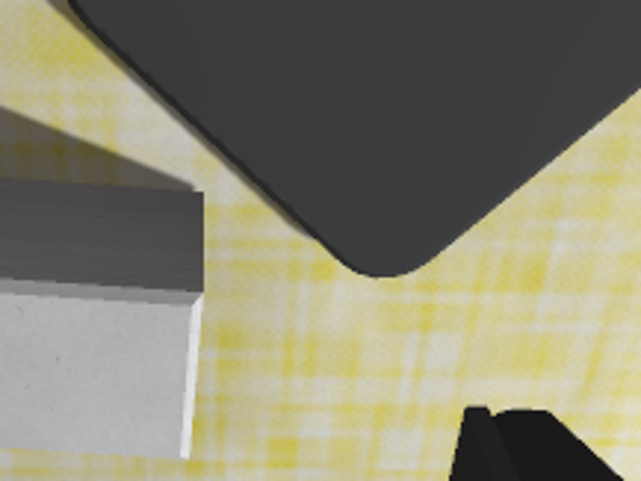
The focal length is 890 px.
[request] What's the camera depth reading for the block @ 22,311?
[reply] The distance from the camera to the block @ 22,311 is 11.1 centimeters.
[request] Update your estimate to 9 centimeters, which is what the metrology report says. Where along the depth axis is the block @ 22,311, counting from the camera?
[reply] The range from the camera to the block @ 22,311 is 9 centimeters.
